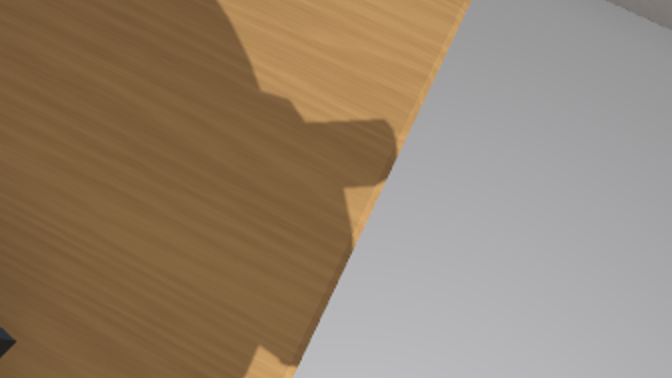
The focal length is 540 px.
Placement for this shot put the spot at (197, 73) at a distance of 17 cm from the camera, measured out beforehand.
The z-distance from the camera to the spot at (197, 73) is 17 cm.
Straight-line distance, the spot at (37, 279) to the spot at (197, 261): 4.3 cm.
